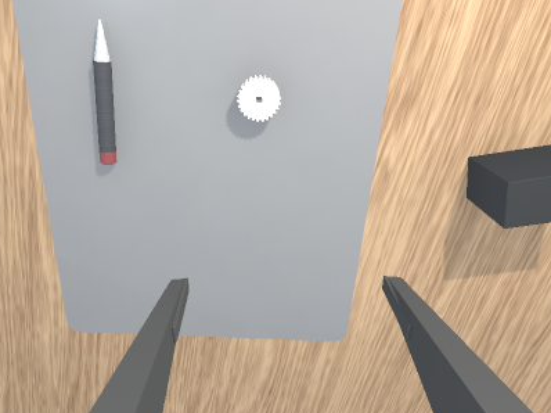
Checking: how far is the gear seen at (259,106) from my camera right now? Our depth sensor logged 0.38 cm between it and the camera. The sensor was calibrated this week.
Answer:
It looks closer to 0.38 metres, so I'd double-check that 0.38 cm.
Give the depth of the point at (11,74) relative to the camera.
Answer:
~0.38 metres
